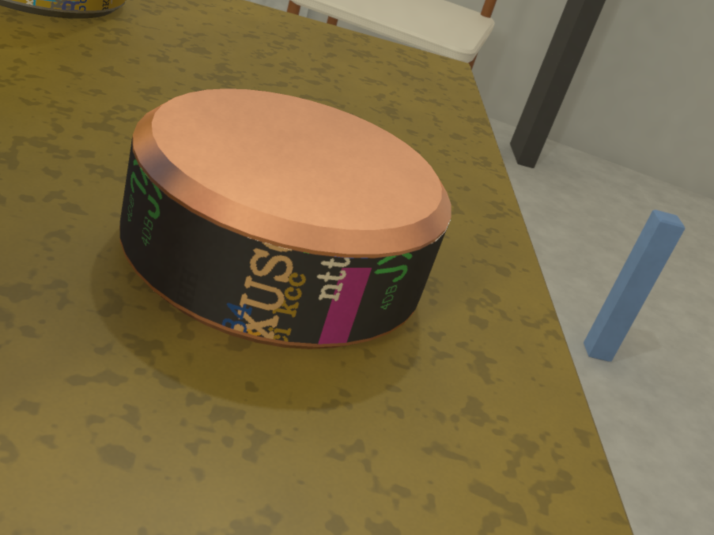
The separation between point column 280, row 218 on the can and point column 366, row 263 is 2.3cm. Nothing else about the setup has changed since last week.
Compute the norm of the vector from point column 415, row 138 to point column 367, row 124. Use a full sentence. A straight line from point column 415, row 138 to point column 367, row 124 would be 10.5cm long.
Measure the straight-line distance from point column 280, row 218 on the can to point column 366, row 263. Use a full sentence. A straight line from point column 280, row 218 on the can to point column 366, row 263 would be 2.3cm long.
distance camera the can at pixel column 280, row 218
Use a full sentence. In camera coordinates, the can at pixel column 280, row 218 has a depth of 18.8cm.
